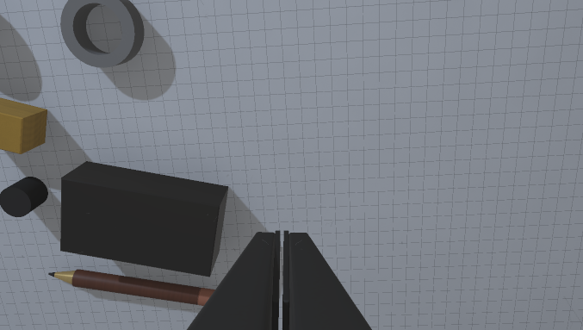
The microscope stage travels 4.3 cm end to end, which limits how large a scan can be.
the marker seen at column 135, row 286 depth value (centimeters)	36.4
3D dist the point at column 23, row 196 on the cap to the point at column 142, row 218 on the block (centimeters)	9.3
